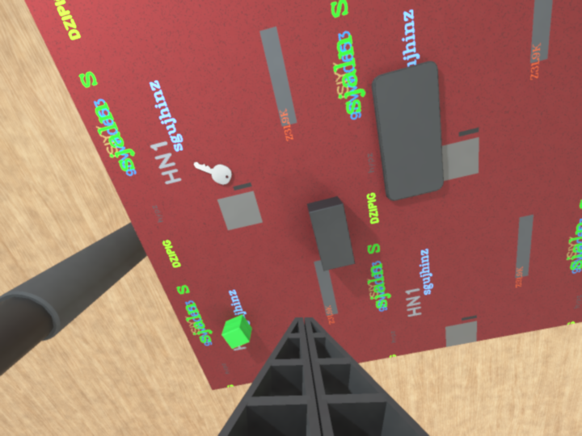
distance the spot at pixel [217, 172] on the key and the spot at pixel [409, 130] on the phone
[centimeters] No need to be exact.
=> Roughly 24 cm in a straight line.
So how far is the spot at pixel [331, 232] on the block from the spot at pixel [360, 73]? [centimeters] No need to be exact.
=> approx 18 cm
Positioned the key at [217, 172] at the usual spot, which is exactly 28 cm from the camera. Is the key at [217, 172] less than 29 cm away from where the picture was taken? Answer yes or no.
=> yes
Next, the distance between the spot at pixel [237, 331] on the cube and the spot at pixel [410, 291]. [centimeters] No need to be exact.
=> I get 24 cm.
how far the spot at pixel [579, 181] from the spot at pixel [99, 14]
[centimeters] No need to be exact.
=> 55 cm
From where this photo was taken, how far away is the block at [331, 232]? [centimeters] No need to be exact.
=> 27 cm.
